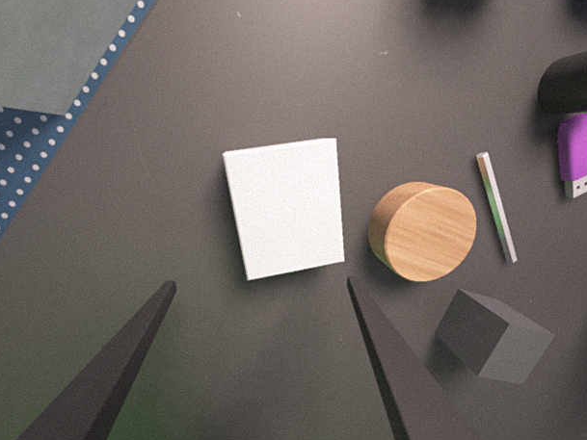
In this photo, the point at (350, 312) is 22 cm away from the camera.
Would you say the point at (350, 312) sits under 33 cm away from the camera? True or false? true
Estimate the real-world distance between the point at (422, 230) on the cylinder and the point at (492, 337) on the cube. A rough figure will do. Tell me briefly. 10 cm
